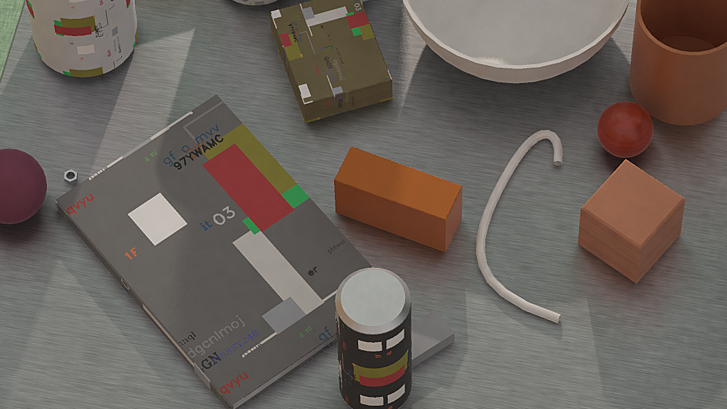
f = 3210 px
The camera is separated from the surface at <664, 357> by 2.4 metres.
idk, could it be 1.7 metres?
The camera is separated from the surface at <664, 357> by 2.4 metres.
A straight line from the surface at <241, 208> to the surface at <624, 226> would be 0.3 metres long.
